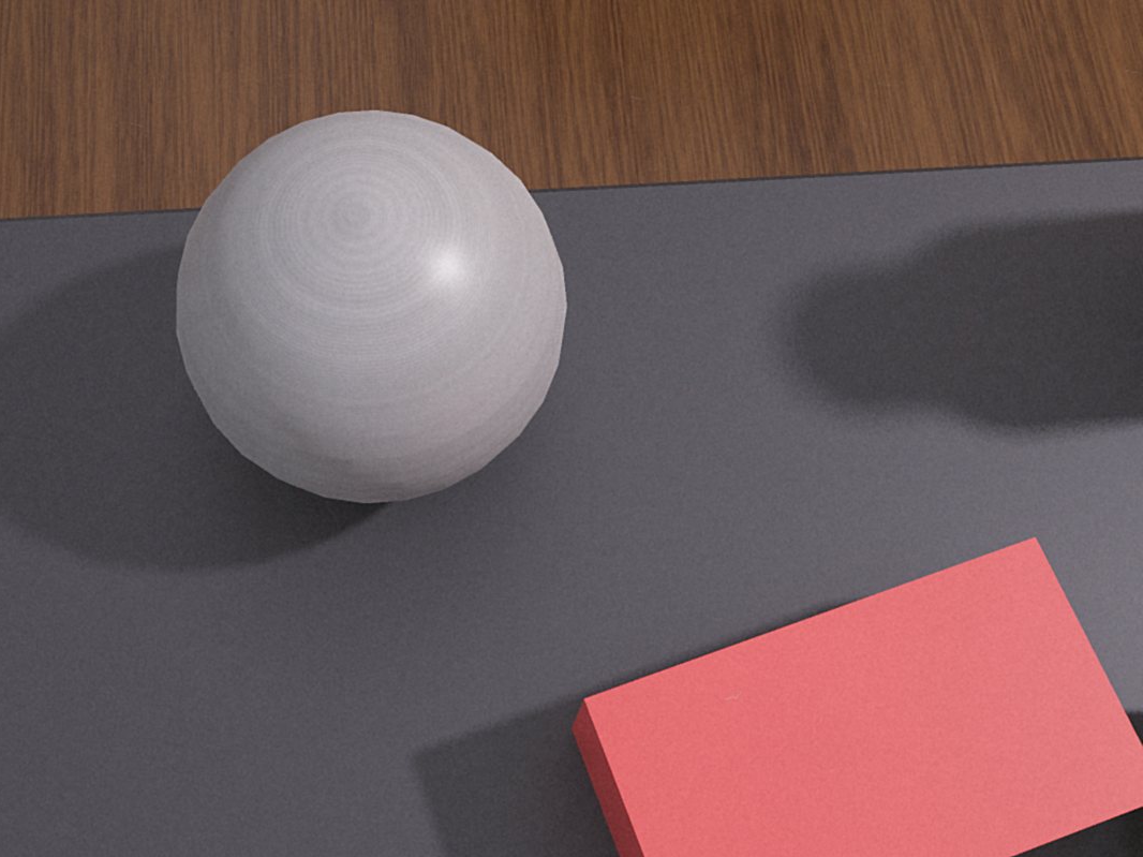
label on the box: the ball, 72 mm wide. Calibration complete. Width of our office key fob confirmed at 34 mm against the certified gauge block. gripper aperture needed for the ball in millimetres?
72 millimetres
